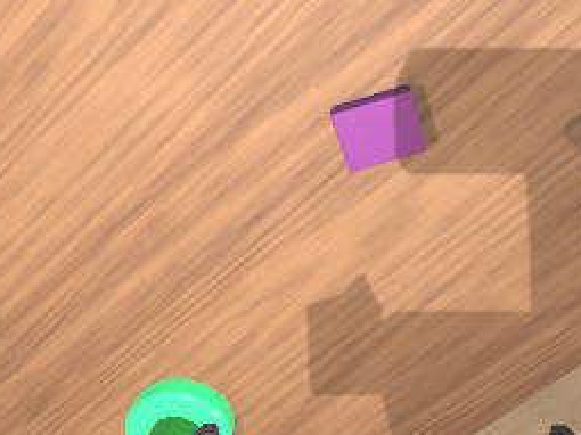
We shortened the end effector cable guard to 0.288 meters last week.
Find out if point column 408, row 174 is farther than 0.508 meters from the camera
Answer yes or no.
no
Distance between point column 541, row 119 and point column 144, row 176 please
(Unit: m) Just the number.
0.289
